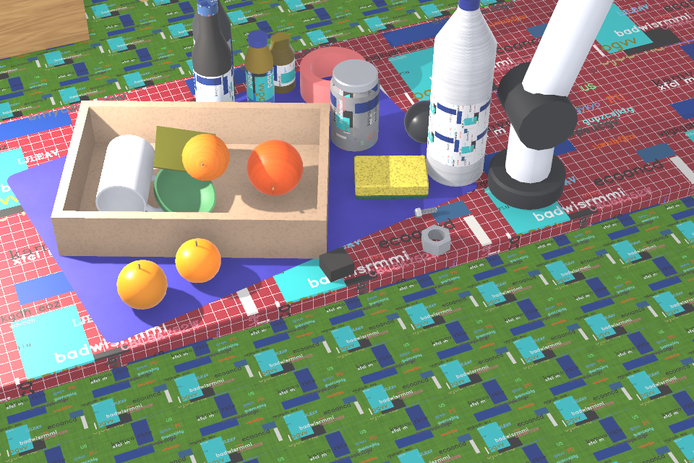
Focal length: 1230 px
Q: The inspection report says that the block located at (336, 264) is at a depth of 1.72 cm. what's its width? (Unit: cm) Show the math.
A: 1.72 cm can't be right, so I'll go by the picture.
Distance from the camera ≈ 171.8 cm
Edge pixels: (322, 270), (350, 259)
Apparent size = sqrt((350 - 322)^2 + (270 - 259)^2) = 30 px
Actual size = distance from the camera * apparent size / focal length = 171.8 * 30 / 1230 = 4.2 cm
